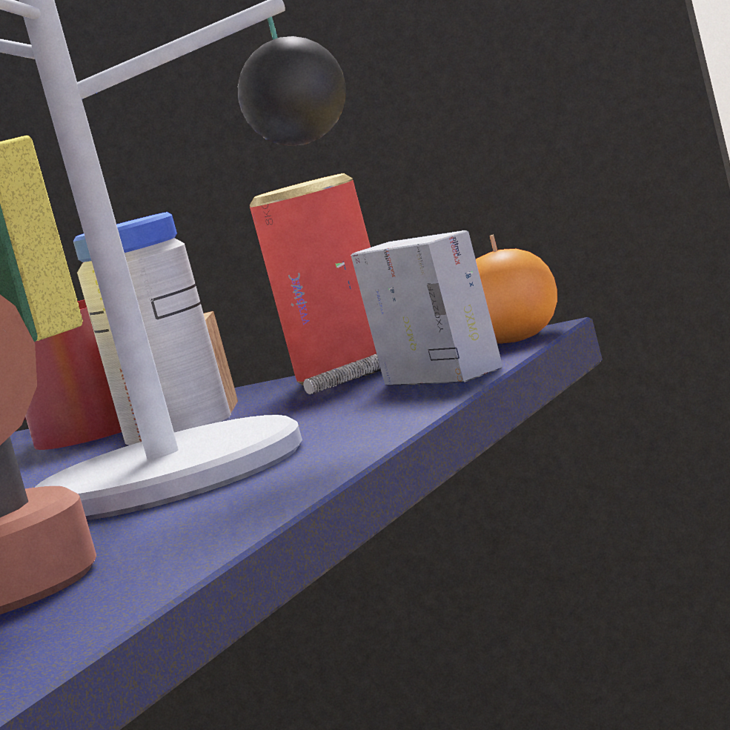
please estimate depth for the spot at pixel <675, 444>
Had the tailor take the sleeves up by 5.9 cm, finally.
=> 163.9 cm
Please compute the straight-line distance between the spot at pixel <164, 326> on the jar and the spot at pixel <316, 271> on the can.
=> 12.3 cm
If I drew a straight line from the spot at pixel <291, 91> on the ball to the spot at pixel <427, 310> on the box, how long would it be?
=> 16 cm
